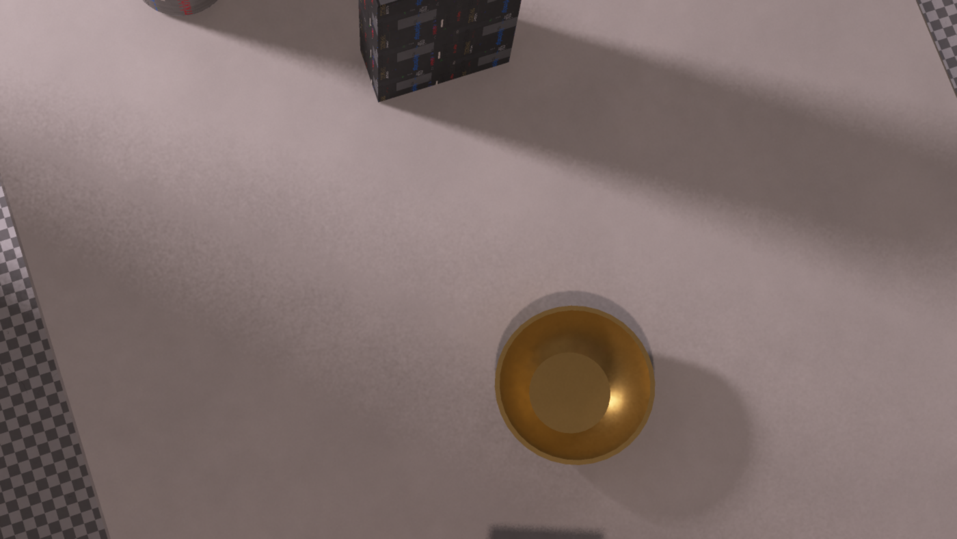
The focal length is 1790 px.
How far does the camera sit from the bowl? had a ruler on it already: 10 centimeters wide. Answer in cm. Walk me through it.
Physical size ≈ 10.0 cm (given)
Edges: (495, 385), (654, 385)
Size in pixels = 654 - 495 = 159 px
Distance from the camera = focal length * physical size / size in pixels = 1790 * 10.0 / 159 = 112.6 cm
